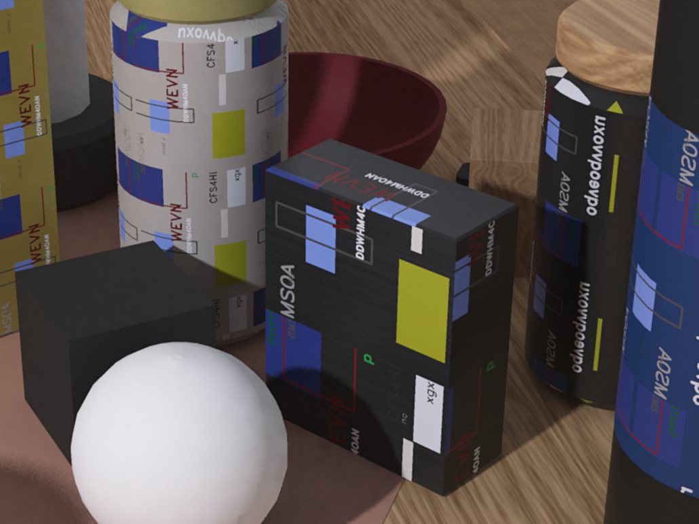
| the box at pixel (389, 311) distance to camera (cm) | 56.1 |
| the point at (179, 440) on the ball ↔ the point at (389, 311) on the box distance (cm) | 9.1 |
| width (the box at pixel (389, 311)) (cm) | 8.4 |
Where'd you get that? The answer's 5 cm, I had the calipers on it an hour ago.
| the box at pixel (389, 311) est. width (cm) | 5 |
